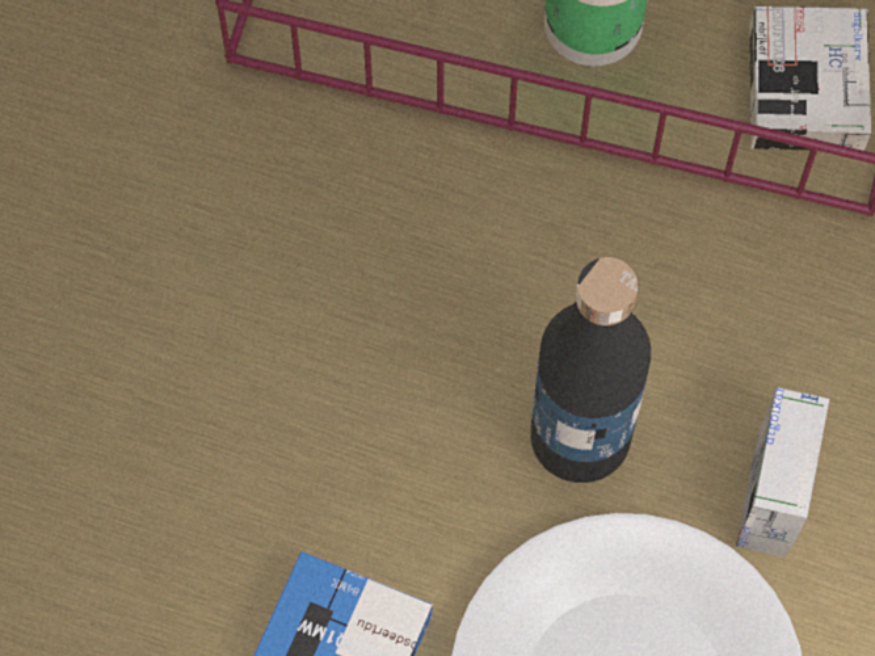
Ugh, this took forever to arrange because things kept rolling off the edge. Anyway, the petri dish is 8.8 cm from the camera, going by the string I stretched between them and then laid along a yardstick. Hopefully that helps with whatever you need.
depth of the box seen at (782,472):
131 cm
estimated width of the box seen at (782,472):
3 cm
